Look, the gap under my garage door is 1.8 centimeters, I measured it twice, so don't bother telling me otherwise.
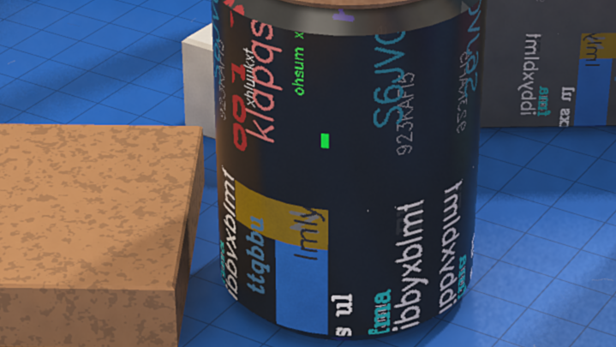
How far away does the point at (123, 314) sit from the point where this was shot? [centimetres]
Somewhere near 48.9 centimeters.
